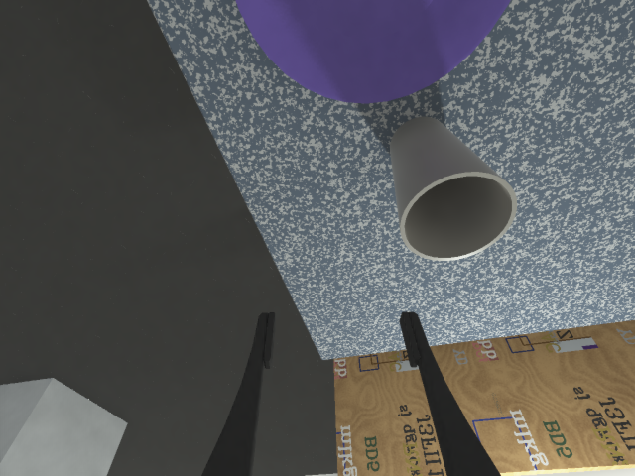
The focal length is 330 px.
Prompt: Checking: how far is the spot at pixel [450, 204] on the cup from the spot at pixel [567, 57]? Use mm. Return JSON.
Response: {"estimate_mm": 143}

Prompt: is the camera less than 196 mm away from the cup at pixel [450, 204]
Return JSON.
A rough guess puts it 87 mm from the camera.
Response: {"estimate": false}

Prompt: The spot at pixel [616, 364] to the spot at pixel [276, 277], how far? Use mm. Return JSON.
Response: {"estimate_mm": 1330}

